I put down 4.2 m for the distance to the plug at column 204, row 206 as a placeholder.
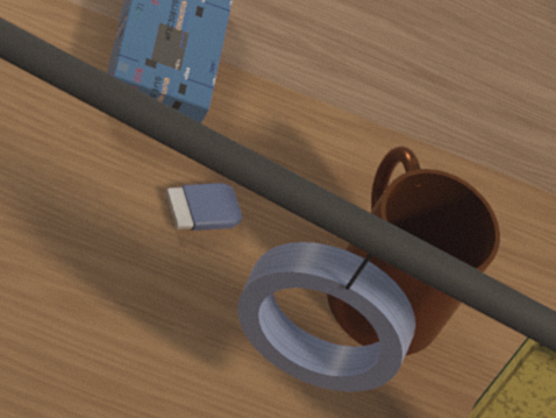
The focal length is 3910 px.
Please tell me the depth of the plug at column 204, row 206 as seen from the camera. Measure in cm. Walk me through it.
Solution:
Real span ~ 4.4 cm
Endpoints: (170, 209), (237, 205)
Span in the image = sqrt((237 - 170)**2 + (209 - 205)**2) = 67 px
Distance from the camera = focal length * real span / span in the image = 3910 * 4.4 / 67 = 256.8 cm
